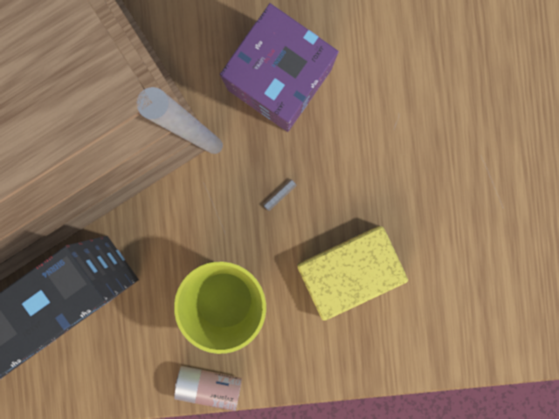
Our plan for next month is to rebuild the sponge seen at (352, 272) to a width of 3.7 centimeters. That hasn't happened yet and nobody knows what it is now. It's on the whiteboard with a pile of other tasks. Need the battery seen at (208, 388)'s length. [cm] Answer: Approximately 6 centimeters.
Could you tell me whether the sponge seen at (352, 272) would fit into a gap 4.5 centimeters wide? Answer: nope
